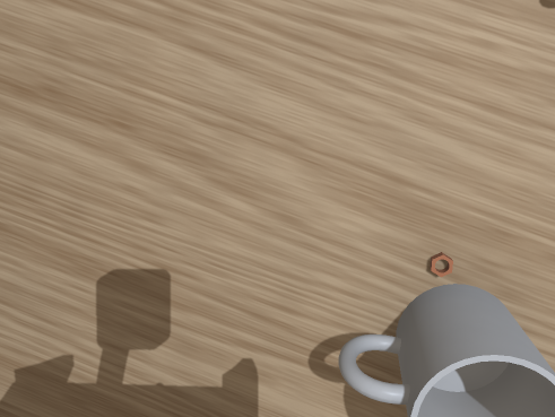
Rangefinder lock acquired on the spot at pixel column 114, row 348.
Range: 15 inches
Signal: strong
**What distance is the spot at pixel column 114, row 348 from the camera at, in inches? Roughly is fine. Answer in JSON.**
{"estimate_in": 15}

